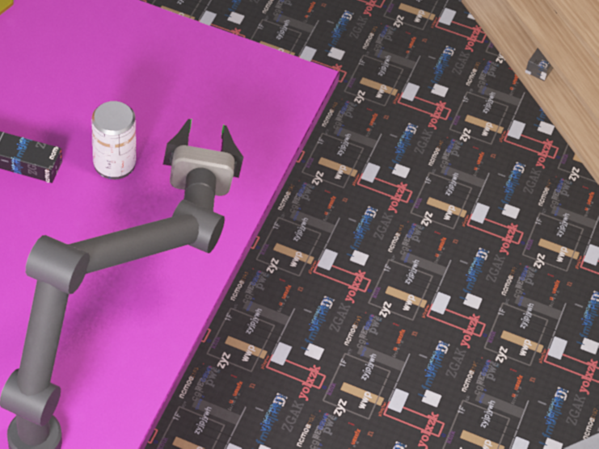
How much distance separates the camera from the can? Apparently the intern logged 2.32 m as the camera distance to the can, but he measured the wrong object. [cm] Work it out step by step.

True span ~ 6.4 cm
Edges: (93, 140), (135, 140)
Span in the image = 135 - 93 = 42 px
Focal length ~ 1730 px
Depth = focal length * true span / span in the image = 1730 * 6.4 / 42 = 263.6 cm
